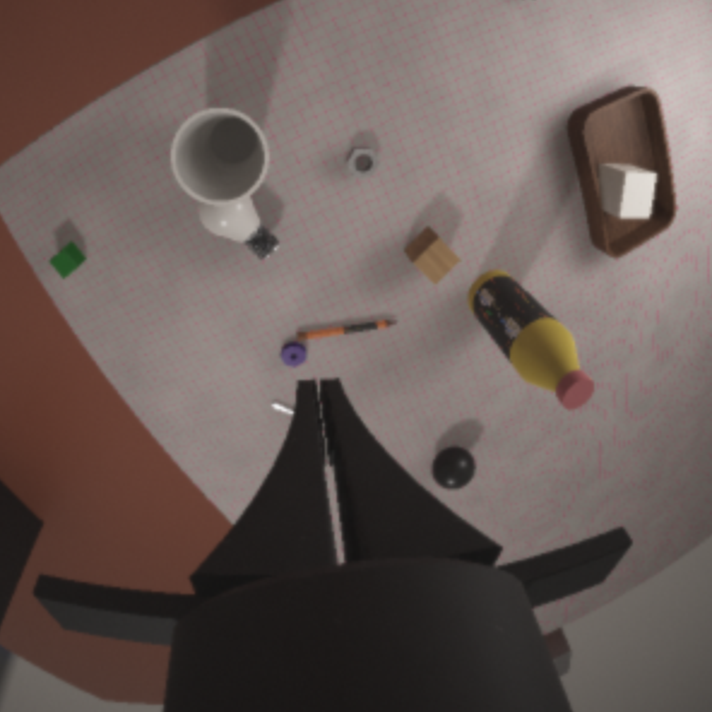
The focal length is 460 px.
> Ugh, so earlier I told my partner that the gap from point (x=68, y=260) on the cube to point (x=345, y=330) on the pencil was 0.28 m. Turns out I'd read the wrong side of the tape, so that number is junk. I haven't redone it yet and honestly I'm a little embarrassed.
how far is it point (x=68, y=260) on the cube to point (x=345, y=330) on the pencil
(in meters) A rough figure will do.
0.29 m
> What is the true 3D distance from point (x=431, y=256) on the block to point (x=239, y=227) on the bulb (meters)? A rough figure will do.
0.18 m
